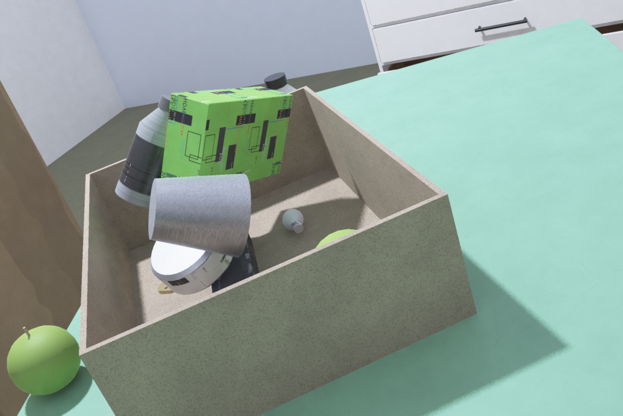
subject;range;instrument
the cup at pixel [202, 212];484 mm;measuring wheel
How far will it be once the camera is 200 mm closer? 284 mm
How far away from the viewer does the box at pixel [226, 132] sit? 573 mm
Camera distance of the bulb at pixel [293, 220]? 644 mm
